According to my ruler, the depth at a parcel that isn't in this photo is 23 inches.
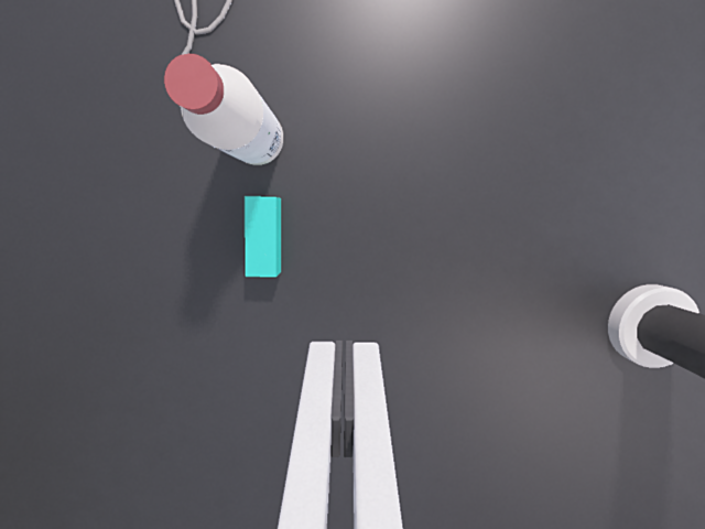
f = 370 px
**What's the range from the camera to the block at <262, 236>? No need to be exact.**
14 inches

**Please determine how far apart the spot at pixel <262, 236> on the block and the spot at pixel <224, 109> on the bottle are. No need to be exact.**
6 inches

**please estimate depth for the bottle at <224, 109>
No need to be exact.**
9 inches

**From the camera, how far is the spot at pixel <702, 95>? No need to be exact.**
15 inches

